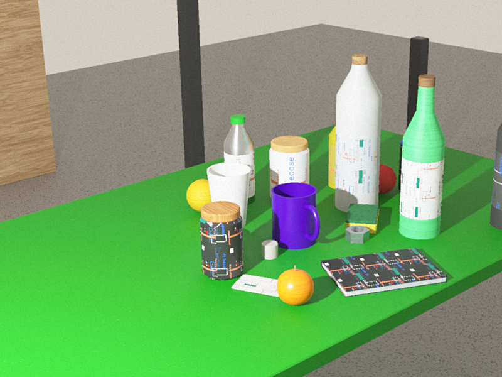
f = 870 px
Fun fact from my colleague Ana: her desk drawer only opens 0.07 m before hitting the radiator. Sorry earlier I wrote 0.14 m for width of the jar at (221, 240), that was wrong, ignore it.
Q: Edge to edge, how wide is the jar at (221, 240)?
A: 0.07 m
